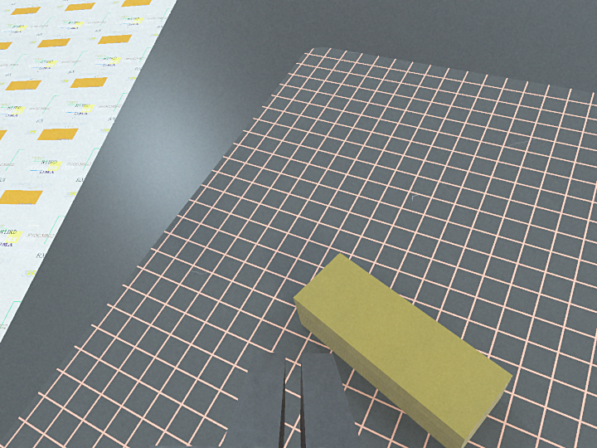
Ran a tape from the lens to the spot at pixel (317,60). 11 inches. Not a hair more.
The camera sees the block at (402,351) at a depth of 6 inches.
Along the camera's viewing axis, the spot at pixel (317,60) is 11 inches out.
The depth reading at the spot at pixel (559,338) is 7 inches.
